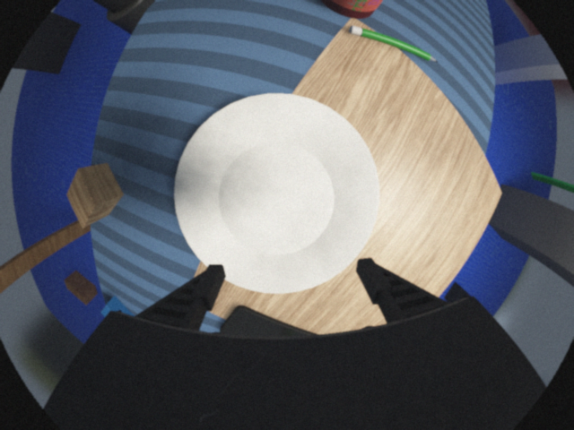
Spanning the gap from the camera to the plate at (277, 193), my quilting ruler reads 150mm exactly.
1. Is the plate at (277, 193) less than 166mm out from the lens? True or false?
True.
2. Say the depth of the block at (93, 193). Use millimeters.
110mm.
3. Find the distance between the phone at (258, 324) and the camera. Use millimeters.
191mm.
